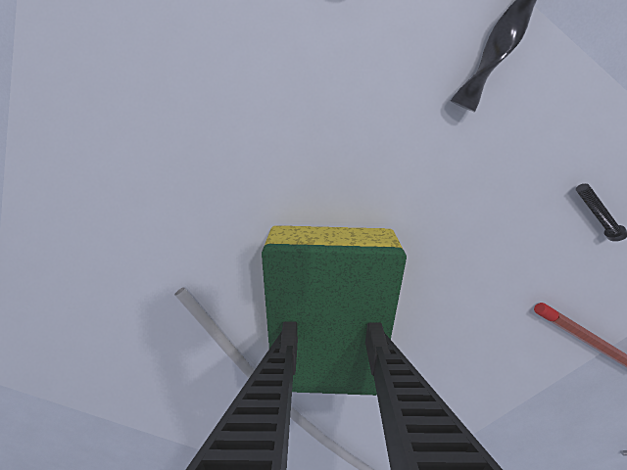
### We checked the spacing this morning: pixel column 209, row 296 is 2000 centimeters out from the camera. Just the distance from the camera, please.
That 2000 centimeters doesn't fit this picture. I'd estimate 16.9 centimeters.

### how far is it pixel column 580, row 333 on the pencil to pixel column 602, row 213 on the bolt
7.8 centimeters

